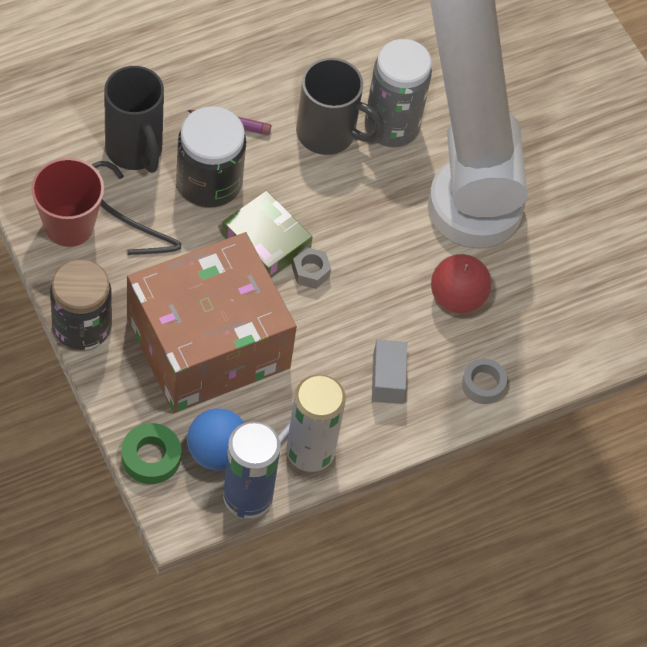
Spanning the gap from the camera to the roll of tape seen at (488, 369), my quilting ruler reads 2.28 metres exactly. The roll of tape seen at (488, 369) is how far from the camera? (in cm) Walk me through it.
Depth ≈ 228.0 cm (your figure)
So the depth is 228.0 cm.
